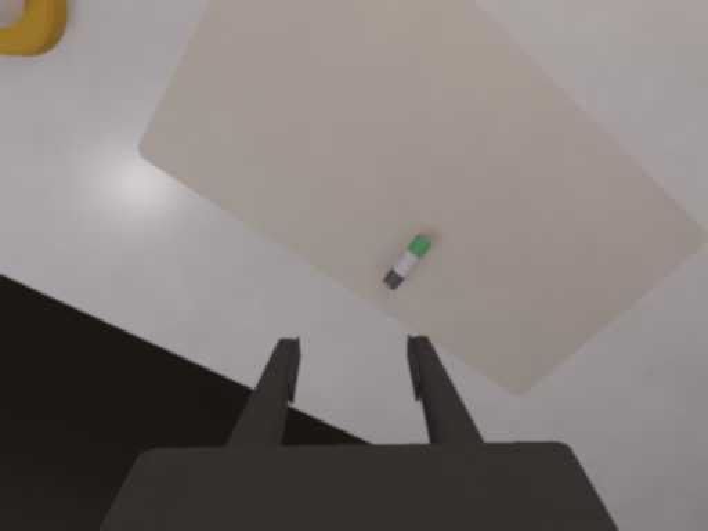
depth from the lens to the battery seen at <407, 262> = 16.2 in
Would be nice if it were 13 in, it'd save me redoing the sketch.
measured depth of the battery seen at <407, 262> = 16.2 in
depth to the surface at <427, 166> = 15.2 in
